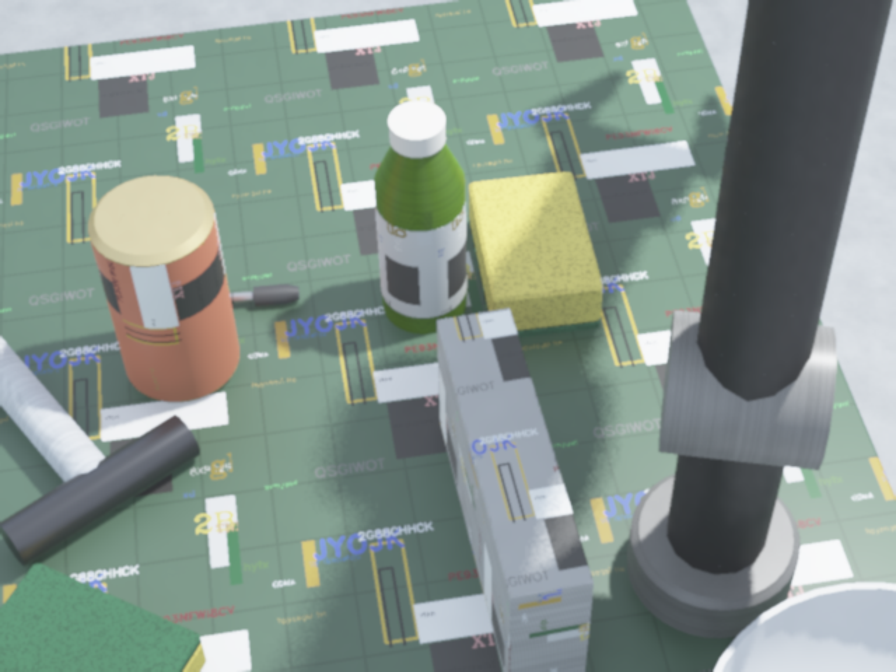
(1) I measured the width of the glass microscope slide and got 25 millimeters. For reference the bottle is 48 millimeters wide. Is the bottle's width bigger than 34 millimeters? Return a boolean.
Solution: True
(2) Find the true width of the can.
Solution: 62 millimeters
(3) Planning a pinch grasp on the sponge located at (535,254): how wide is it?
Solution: 66 millimeters wide.
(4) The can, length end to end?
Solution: 130 millimeters.
